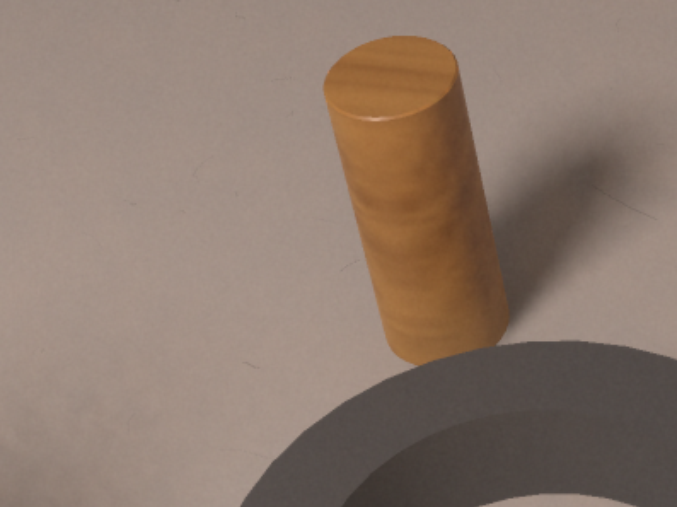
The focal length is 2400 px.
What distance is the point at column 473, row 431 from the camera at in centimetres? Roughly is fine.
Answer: 47 centimetres
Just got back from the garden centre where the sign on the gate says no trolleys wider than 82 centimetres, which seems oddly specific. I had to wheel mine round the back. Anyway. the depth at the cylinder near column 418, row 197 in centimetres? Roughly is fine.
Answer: 48 centimetres
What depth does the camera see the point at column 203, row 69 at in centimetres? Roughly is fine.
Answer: 61 centimetres
